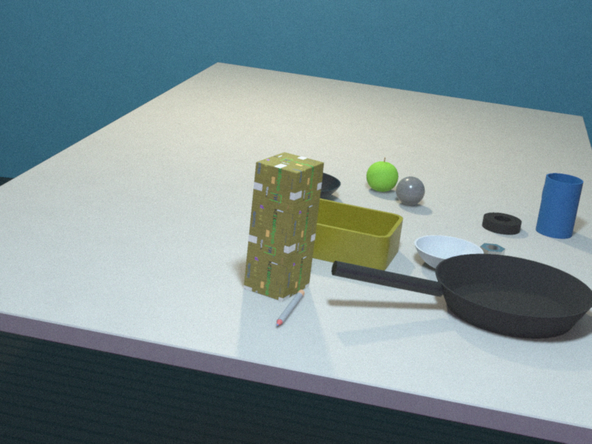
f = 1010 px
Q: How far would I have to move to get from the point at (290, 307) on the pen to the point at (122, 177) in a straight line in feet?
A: about 2.1 feet
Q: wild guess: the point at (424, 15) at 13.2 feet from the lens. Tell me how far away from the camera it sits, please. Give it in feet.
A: about 12.9 feet
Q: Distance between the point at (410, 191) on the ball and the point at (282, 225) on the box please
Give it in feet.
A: about 1.8 feet
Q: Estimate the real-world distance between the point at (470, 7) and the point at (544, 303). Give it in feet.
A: about 8.4 feet
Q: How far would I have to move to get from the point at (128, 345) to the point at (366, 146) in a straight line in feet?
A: about 3.8 feet
